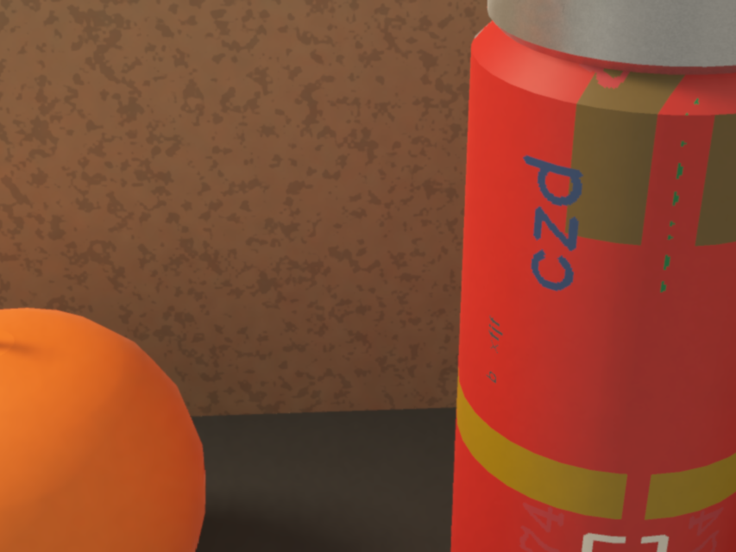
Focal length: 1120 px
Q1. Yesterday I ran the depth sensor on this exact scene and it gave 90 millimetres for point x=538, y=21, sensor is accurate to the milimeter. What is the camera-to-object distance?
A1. You said it's 90 millimetres.

